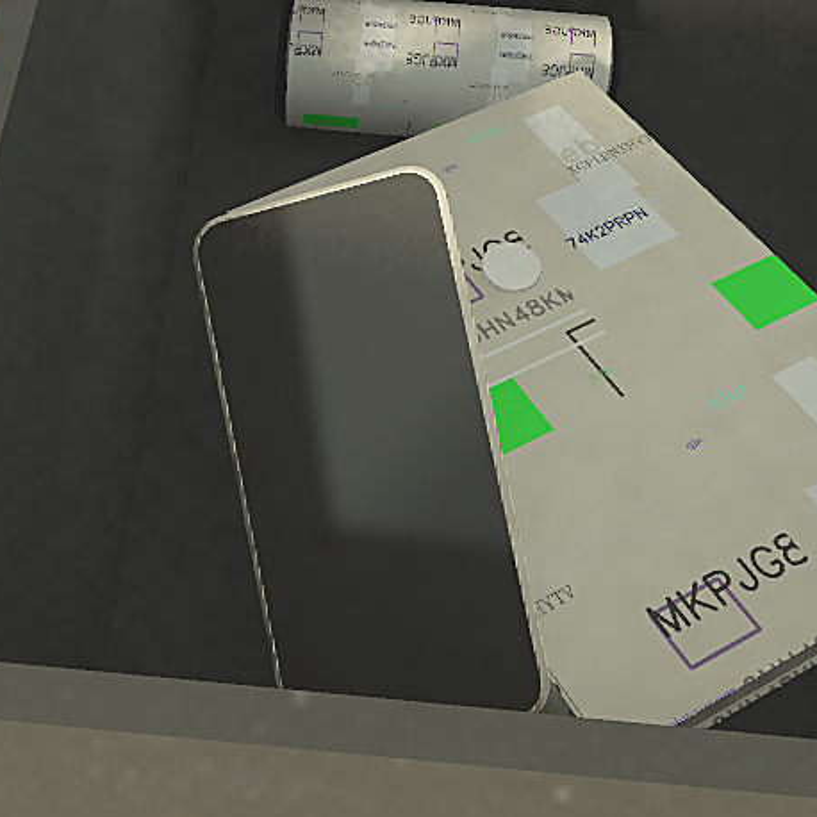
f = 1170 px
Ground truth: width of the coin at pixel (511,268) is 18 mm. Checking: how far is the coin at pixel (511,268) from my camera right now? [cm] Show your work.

Real size = 1.8 cm (given)
Edge pixels: (486, 255), (537, 281)
Size in pixels = √((537 − 486)² + (281 − 255)²) = 57 px
Distance from the camera = focal length × real size / size in pixels = 1170 × 1.8 / 57 = 36.9 cm
